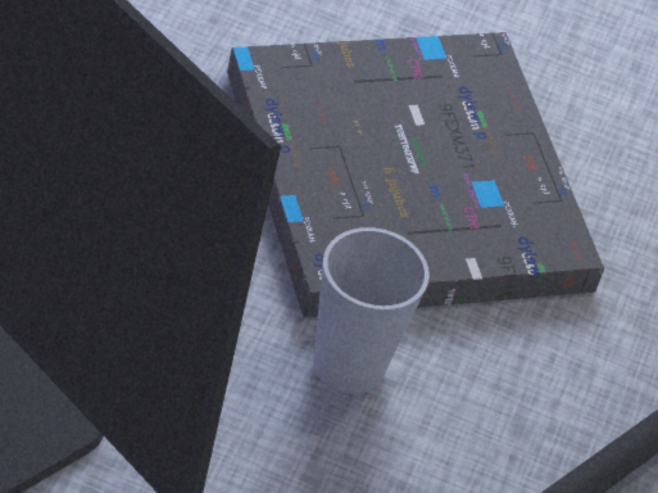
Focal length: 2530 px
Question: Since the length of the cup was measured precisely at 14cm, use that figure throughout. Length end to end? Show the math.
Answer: Actual span ≈ 14.0 cm, as given
Answer: 14.0 cm
